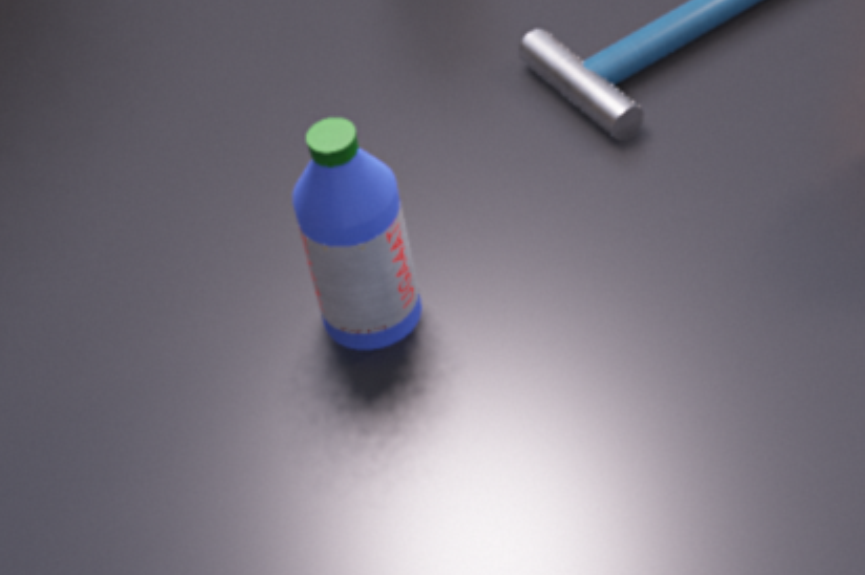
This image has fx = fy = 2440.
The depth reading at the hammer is 1.71 meters.
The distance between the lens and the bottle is 1.5 meters.
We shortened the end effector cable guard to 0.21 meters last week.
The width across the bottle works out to 0.06 meters.
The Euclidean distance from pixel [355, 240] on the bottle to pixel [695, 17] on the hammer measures 0.35 meters.
